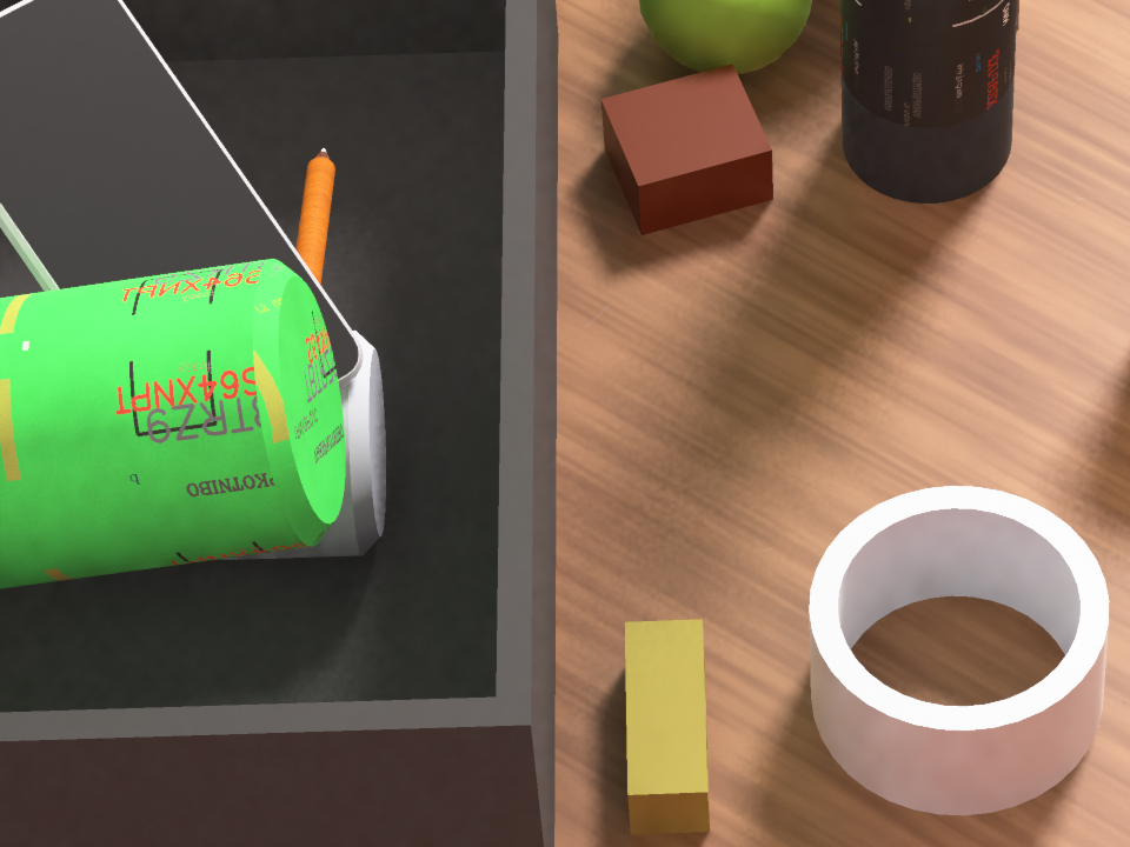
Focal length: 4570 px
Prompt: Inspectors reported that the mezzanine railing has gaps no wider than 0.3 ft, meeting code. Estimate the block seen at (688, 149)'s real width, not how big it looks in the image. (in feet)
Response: 0.2

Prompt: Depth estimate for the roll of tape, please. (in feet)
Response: 4.8

